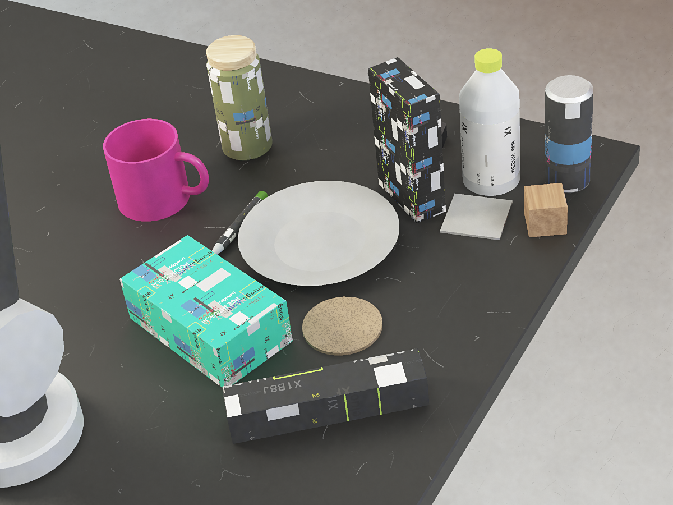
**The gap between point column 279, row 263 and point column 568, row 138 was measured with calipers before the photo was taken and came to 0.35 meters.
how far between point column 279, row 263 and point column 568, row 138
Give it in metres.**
Using the given value, 0.35 meters.

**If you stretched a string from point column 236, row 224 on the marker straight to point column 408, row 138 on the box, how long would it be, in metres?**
I get 0.23 meters.

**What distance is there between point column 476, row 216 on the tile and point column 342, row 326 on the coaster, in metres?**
It comes to 0.22 meters.

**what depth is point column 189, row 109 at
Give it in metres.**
The depth is 1.74 meters.

